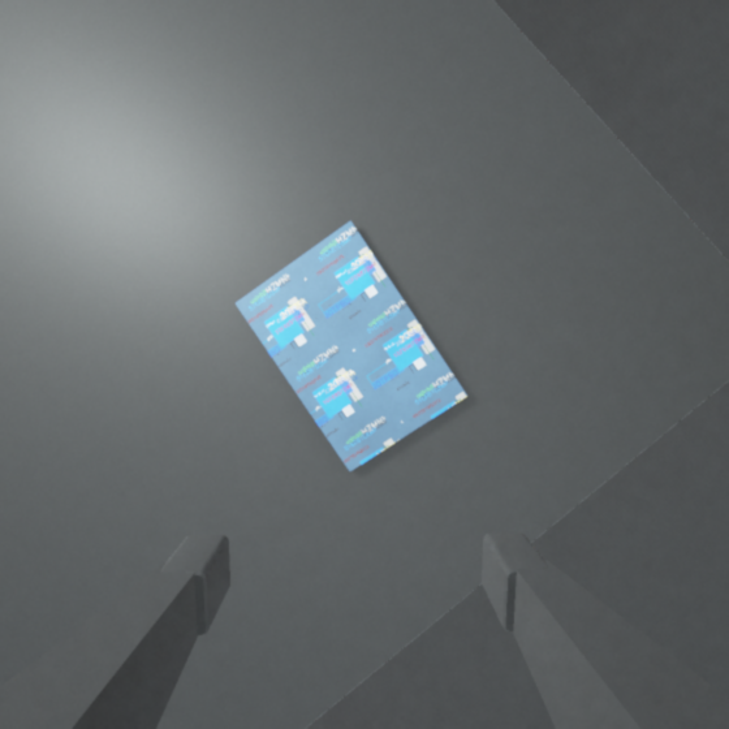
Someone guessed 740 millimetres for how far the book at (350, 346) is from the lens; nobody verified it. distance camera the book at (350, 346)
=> It's 360 millimetres away.
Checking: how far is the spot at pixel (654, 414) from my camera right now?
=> Depth: 358 millimetres.
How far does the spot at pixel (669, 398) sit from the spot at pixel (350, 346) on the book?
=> approx 318 millimetres
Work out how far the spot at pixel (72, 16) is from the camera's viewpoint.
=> Approximately 362 millimetres.
